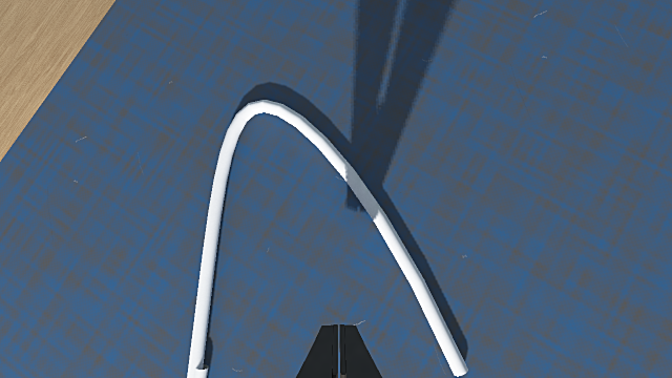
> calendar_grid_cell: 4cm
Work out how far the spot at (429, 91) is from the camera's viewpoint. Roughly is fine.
18cm.
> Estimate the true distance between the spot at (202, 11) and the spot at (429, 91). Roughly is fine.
14cm.
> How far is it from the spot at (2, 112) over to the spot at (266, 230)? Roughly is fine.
162cm.
